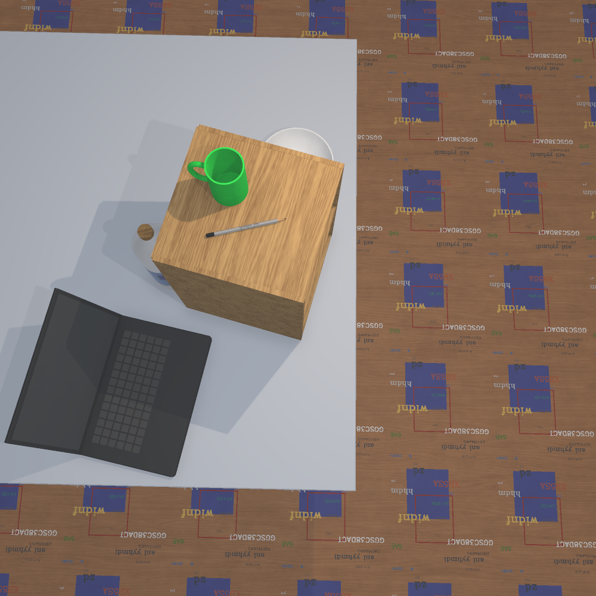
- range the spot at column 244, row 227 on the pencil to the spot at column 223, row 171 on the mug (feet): 0.4
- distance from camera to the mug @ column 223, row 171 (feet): 4.1
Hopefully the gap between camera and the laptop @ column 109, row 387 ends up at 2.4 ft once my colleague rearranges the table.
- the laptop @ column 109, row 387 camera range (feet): 5.1
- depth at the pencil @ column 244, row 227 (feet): 4
